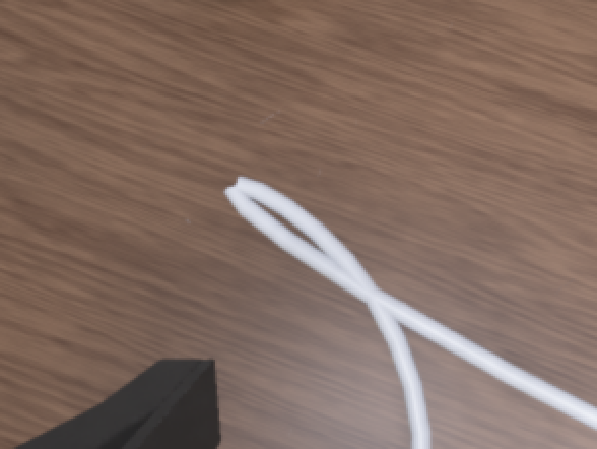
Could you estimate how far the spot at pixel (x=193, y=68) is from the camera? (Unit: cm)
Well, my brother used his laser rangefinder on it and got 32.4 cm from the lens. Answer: 32.4
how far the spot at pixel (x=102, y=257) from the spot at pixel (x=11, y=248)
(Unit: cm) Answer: 4.5
